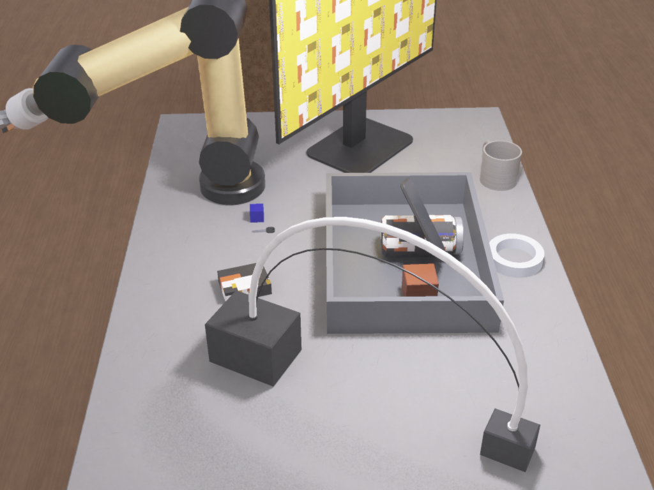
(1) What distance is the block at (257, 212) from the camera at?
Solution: 1.72 m
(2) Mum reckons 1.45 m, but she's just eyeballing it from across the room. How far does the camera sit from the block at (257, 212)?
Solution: 1.72 m
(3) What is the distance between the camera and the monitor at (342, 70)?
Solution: 1.78 m
